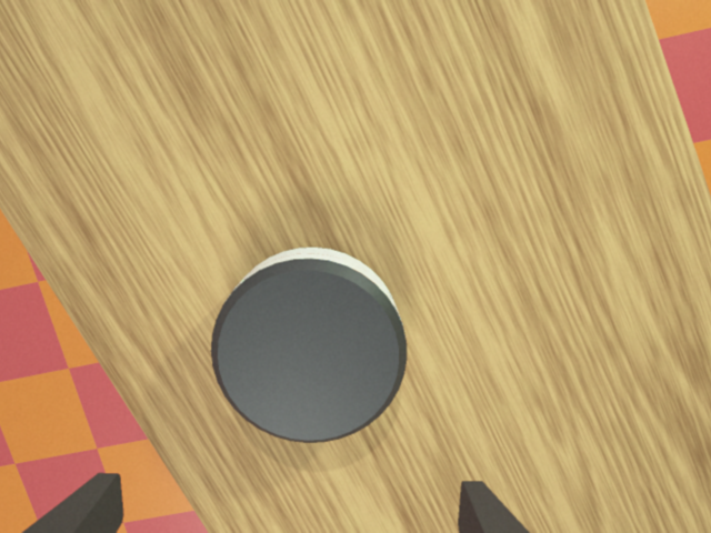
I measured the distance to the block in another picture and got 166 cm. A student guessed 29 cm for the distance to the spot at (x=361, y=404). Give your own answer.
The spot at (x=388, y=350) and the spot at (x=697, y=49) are 19 cm apart.
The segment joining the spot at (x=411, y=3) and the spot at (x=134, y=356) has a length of 21 cm.
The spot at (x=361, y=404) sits 20 cm from the camera.
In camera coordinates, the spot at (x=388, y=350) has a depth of 20 cm.
